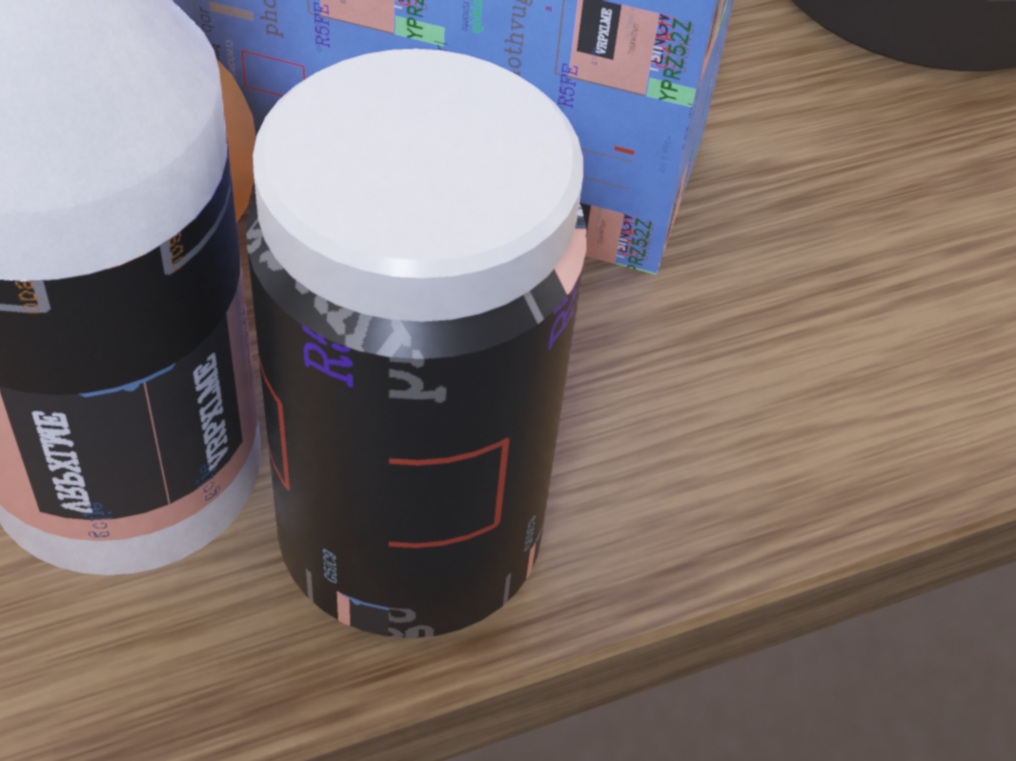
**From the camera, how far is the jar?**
25.5 centimeters

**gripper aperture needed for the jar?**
6 centimeters

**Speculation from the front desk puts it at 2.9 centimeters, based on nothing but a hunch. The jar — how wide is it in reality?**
6 centimeters

